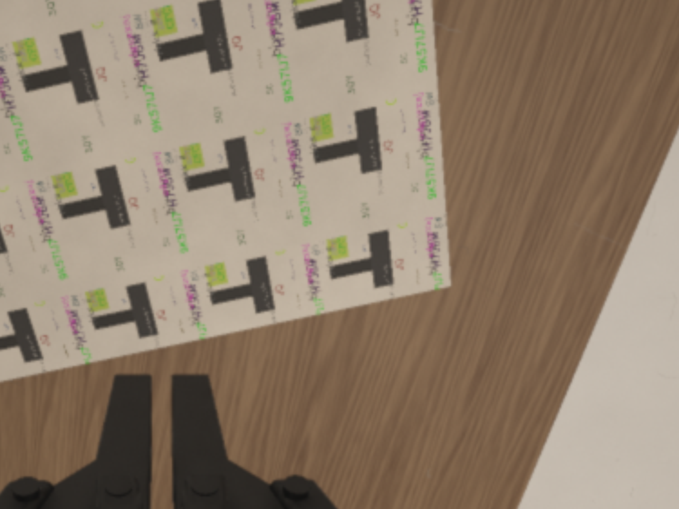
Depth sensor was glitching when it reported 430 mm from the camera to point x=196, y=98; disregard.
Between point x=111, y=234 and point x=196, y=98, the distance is 78 mm.
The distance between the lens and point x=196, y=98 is 359 mm.
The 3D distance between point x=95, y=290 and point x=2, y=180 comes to 72 mm.
